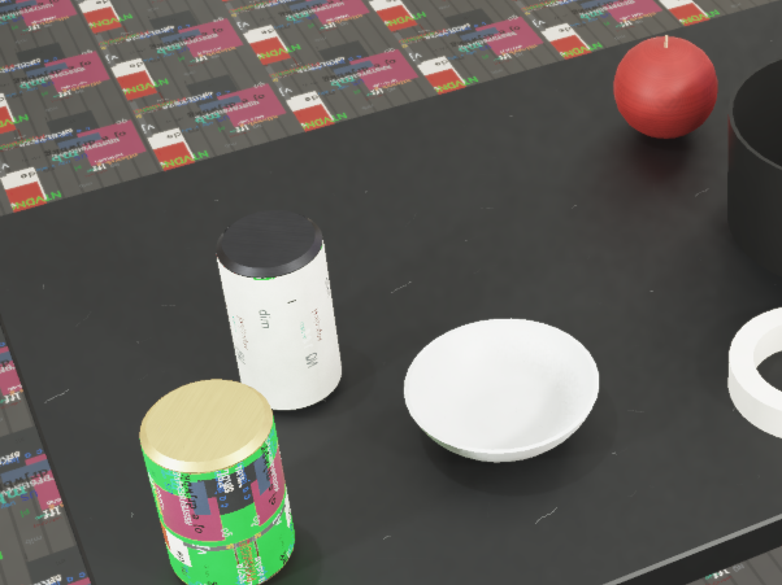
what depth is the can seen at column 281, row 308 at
1.091 meters
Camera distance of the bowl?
1.161 meters
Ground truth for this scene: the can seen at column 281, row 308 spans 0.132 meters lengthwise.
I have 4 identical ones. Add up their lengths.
0.528 meters
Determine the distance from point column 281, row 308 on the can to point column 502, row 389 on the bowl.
0.16 meters
